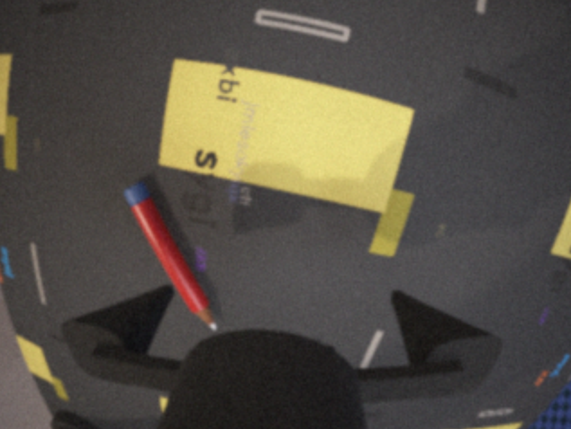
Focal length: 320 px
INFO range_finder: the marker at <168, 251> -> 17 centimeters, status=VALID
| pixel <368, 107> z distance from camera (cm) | 14.9 |
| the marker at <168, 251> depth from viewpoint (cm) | 17 |
